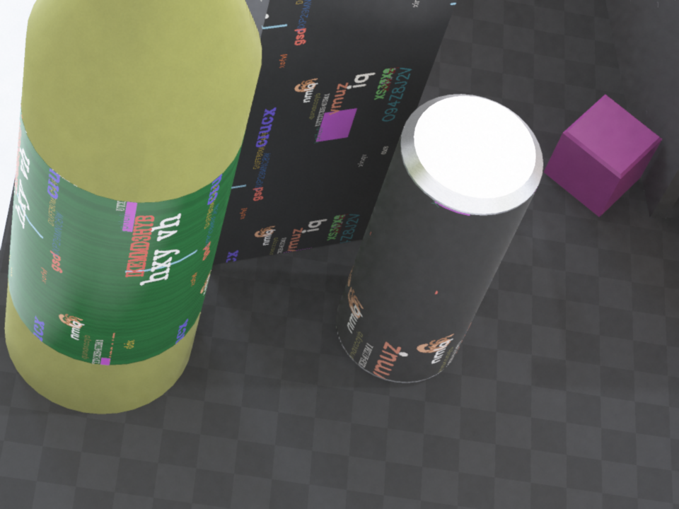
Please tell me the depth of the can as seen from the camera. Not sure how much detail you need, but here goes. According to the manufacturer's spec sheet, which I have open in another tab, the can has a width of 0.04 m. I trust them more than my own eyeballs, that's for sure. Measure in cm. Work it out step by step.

Actual size ≈ 4.0 cm (from the question)
Edges: (371, 215), (500, 262)
Size in the image = √((500 − 371)² + (262 − 215)²) = 137 px
Focal length ≈ 1830 px
Depth = focal length × actual size / size in the image = 1830 × 4.0 / 137 = 53.4 cm
